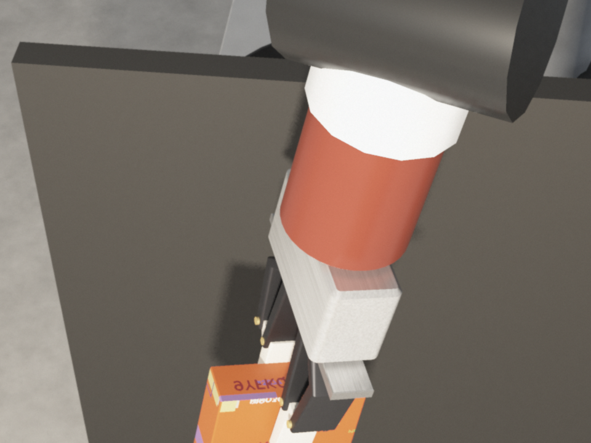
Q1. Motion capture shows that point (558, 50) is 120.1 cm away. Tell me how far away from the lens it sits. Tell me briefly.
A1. 120.1 cm, going by the figure you gave.

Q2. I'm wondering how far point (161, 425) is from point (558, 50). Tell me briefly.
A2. 46.4 cm

